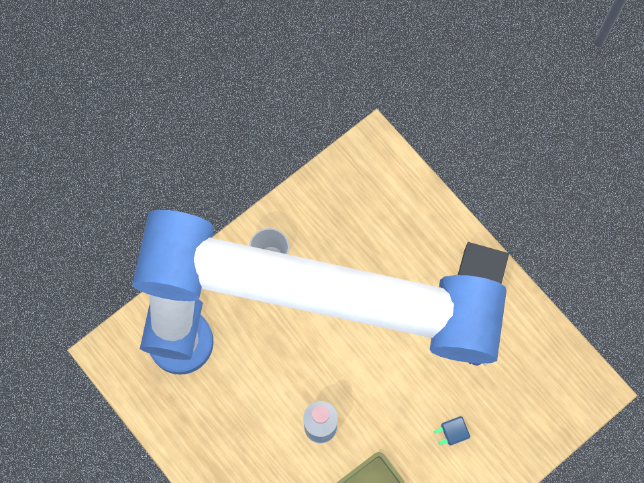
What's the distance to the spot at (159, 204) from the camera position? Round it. 3.2 meters
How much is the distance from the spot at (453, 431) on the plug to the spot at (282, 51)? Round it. 1.4 meters
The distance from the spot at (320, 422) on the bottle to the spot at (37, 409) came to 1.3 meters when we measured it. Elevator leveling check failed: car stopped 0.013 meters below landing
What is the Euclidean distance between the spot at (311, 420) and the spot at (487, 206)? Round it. 1.3 meters
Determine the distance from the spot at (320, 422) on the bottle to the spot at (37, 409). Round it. 1.3 meters
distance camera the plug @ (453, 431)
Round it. 2.4 meters
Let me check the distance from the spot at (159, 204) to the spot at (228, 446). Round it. 1.2 meters
